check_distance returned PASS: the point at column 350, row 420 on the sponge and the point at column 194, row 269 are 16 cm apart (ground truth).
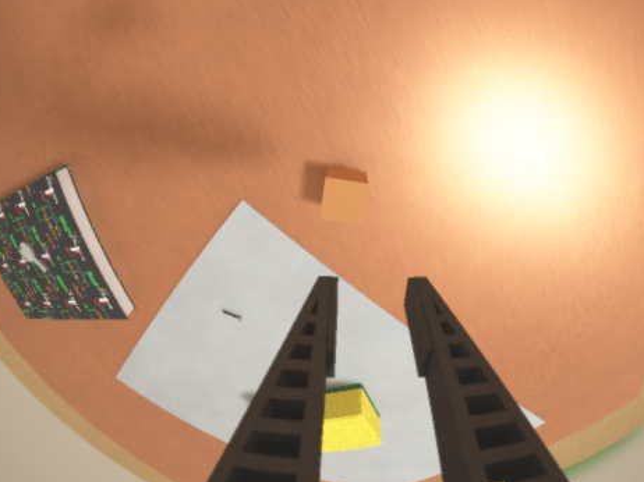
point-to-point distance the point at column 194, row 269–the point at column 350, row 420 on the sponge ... 16 cm.
